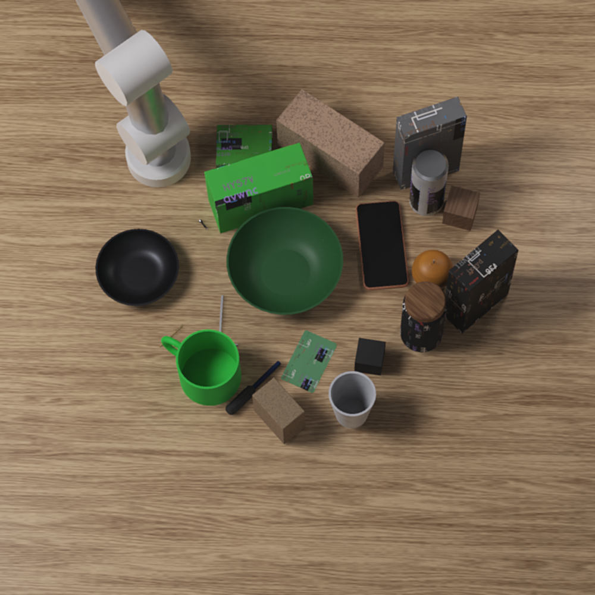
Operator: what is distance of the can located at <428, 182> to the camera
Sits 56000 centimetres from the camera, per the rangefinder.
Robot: 56000 centimetres can't be right. It looks like about 277 centimetres.
